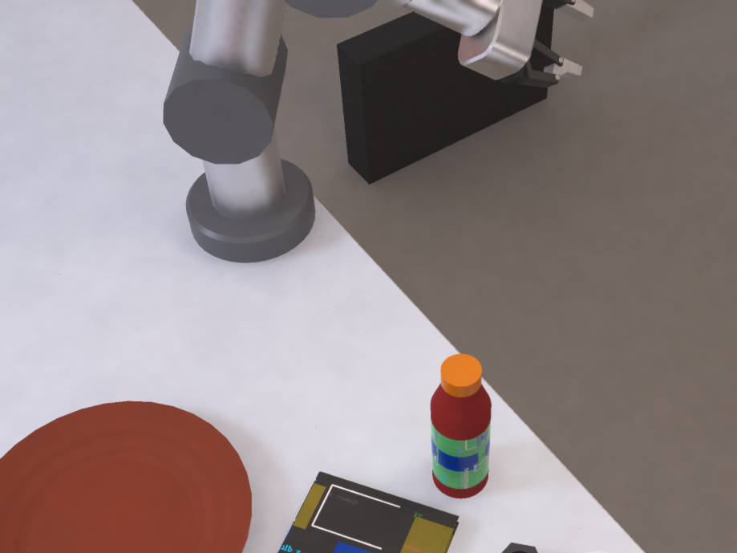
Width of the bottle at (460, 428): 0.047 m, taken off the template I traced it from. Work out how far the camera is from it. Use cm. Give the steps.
True size = 4.7 cm (from the question)
Endpoints: (431, 426), (490, 426)
Size in the image = 490 - 431 = 59 px
Focal length ≈ 1090 px
Depth = focal length × true size / size in the image = 1090 × 4.7 / 59 = 86.8 cm
